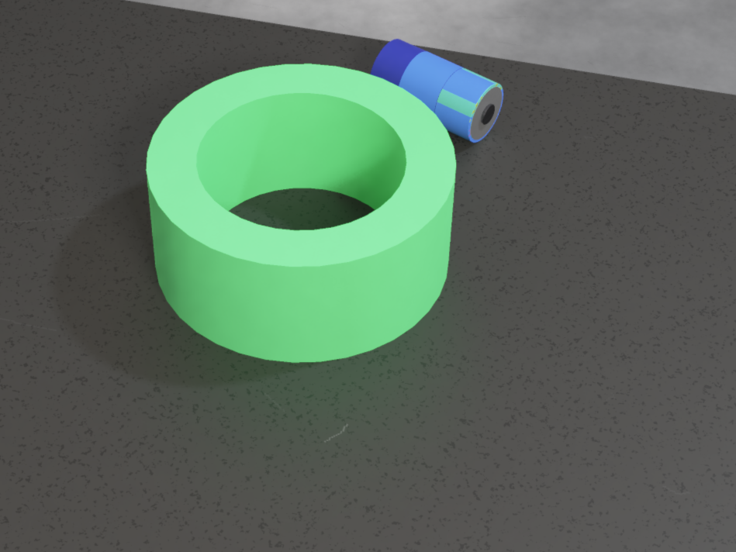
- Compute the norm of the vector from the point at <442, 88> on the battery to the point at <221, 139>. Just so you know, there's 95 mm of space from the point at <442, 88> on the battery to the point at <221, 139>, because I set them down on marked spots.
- 95 mm.
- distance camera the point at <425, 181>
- 555 mm.
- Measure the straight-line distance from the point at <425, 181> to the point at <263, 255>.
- 64 mm.
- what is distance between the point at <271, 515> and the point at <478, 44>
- 1277 mm.
